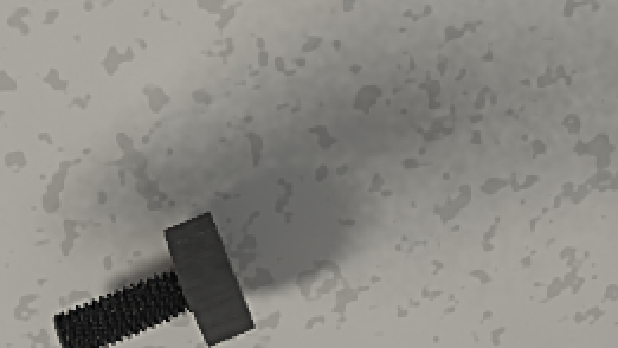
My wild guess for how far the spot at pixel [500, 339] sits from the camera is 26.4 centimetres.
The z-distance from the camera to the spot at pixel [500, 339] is 20.2 centimetres.
